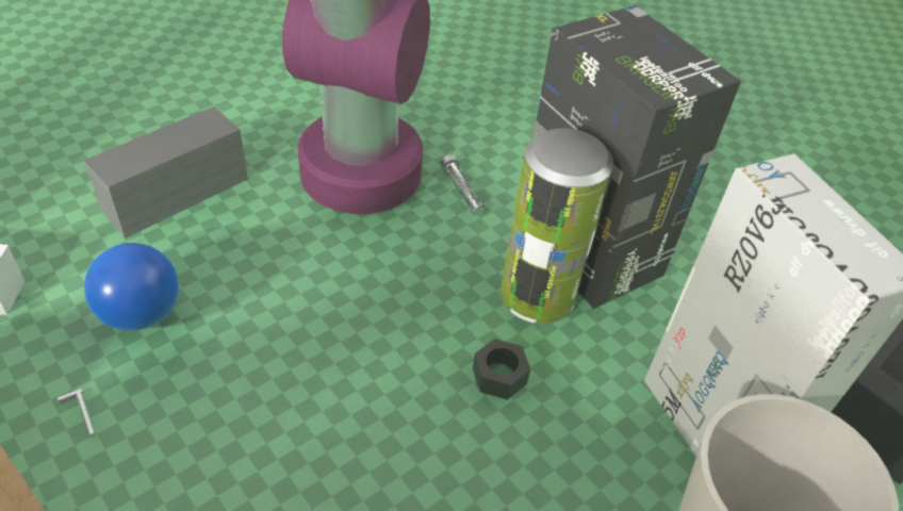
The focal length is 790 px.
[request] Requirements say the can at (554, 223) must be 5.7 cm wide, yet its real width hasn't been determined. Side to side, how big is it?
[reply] 5.1 cm
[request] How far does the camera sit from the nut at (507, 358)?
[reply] 51.4 cm
